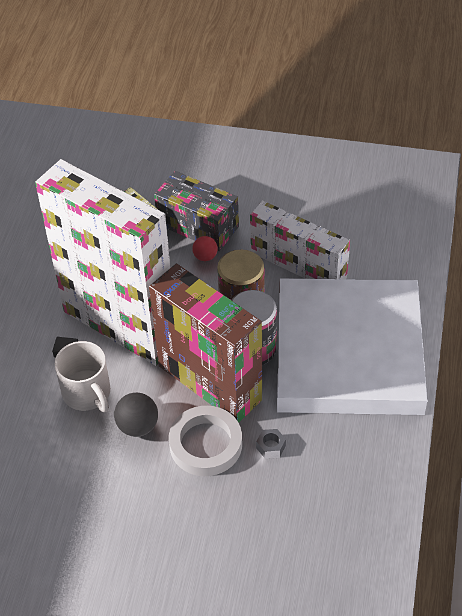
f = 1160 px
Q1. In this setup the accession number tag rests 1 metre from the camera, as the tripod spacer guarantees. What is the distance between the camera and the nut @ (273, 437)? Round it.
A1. around 1.8 metres

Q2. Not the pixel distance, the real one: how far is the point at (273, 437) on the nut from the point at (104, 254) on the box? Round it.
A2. around 0.4 metres

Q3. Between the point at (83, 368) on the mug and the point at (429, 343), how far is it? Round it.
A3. around 0.6 metres

